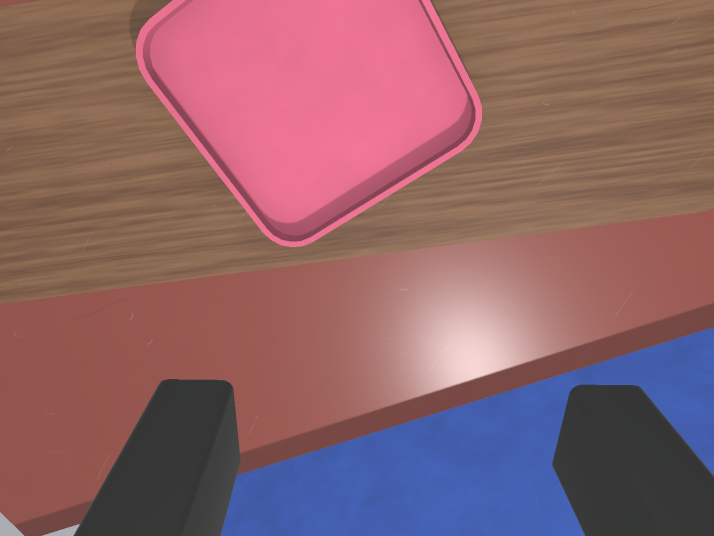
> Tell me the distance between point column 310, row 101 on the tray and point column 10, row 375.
368 mm.
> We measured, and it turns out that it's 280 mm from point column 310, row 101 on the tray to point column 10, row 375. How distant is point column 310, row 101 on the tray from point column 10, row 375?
280 mm.
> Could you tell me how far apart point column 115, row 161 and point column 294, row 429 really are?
218 mm.
